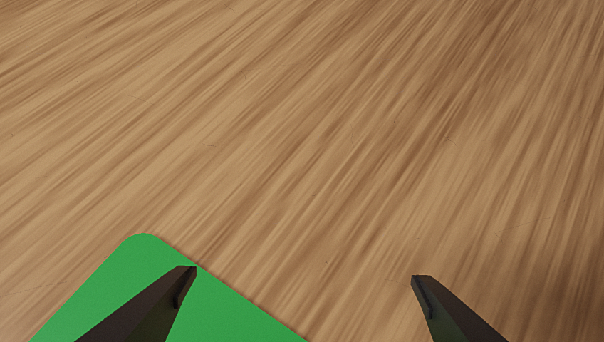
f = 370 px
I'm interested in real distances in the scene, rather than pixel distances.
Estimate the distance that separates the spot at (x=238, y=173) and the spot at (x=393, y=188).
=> 125 millimetres
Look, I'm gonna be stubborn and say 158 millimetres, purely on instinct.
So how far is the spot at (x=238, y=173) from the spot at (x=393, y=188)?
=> 125 millimetres
